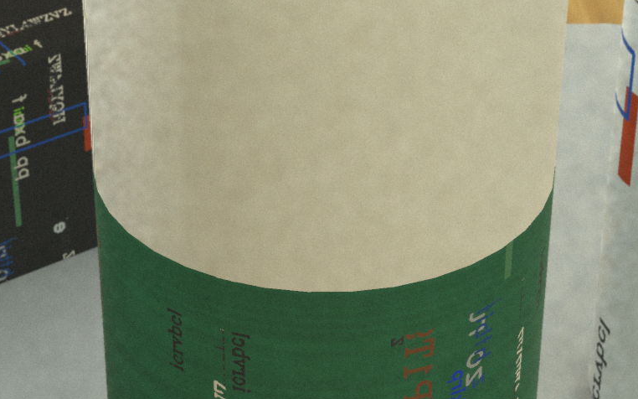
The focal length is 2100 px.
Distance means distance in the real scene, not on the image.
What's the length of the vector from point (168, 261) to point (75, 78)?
Approximately 10 inches.
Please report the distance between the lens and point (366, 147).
Maybe 14 inches.
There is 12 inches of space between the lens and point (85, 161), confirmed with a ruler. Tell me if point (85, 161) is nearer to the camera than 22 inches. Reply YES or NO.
YES
